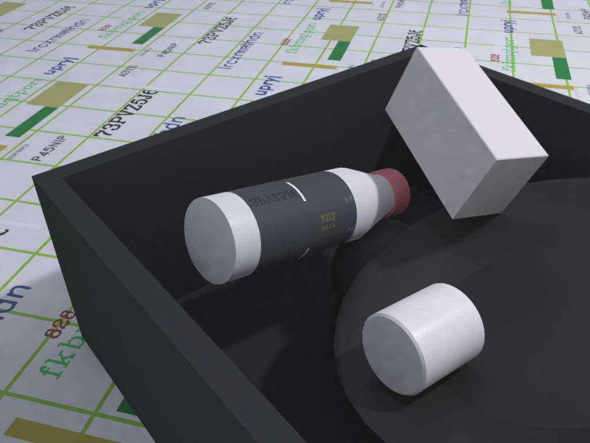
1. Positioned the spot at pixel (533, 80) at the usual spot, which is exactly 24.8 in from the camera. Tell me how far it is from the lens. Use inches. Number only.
24.8
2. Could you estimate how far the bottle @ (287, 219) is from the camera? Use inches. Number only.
10.6
